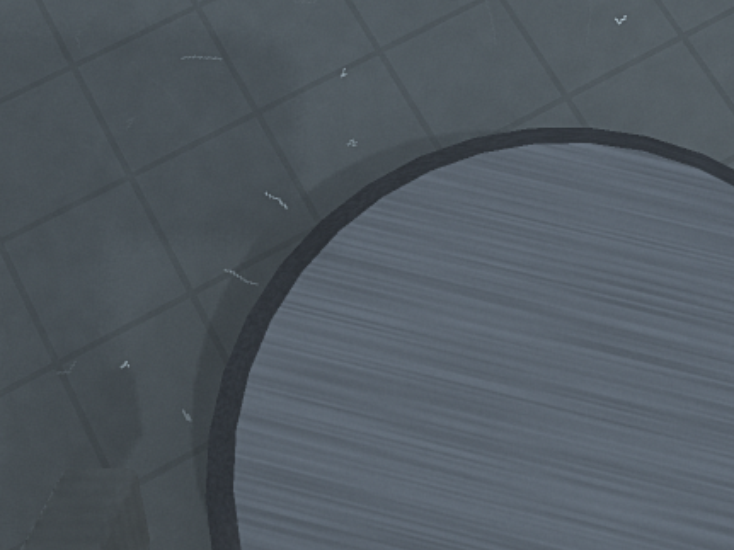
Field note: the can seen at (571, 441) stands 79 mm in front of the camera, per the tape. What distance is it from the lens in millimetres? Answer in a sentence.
Seen from the camera, the can seen at (571, 441) lies at a depth of 79mm.
